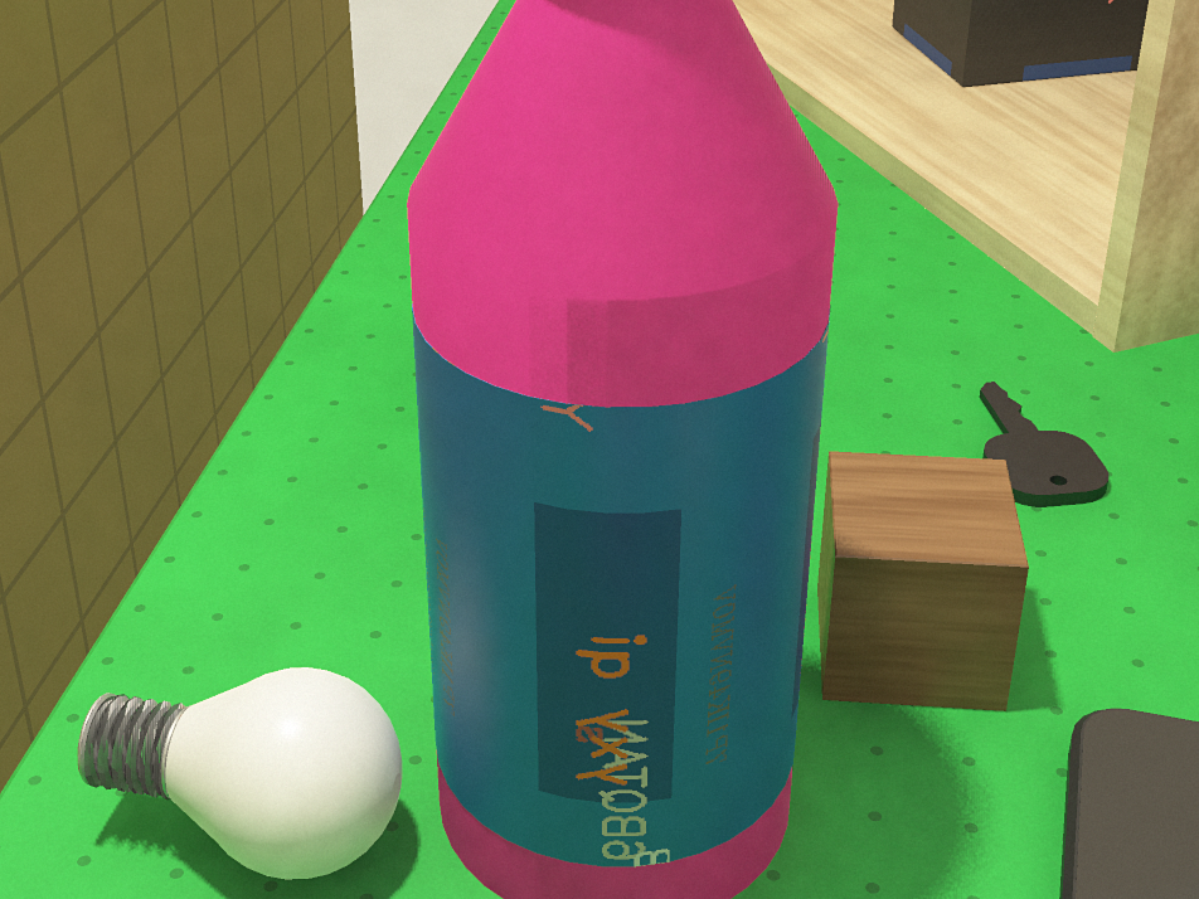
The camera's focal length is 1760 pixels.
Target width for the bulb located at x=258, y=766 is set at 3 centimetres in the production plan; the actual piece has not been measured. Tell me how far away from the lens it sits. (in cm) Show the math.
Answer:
Actual span ≈ 3.0 cm
Edges: (230, 690), (254, 869)
Span in pixels = √((254 - 230)² + (869 - 690)²) = 181 px
Distance from the camera = focal length × actual span / span in pixels = 1760 × 3.0 / 181 = 29.2 cm
